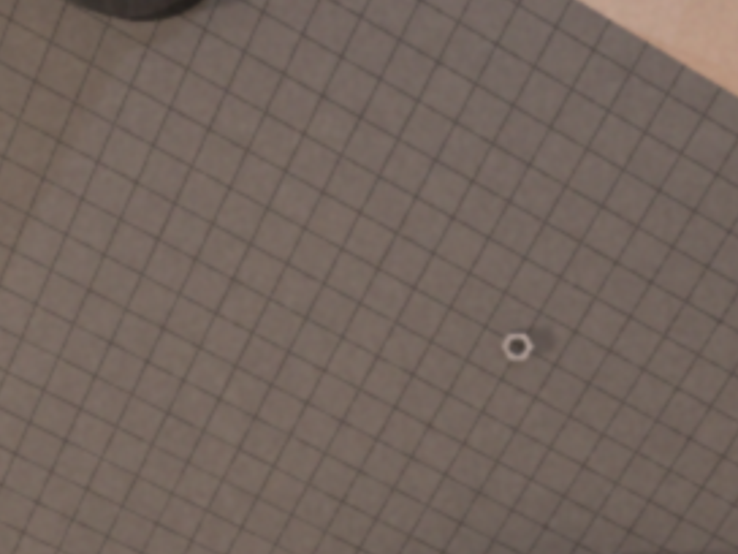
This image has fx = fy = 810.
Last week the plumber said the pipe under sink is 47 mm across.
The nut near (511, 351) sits 379 mm from the camera.
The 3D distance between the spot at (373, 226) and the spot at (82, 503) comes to 209 mm.
